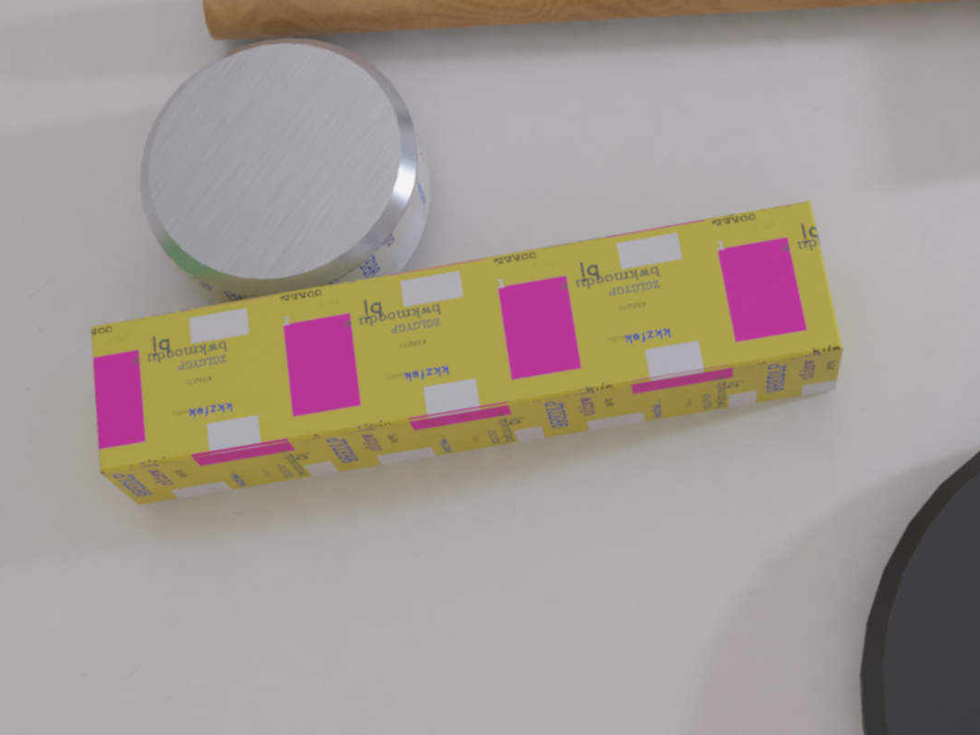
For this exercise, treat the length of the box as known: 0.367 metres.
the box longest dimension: 0.367 metres.
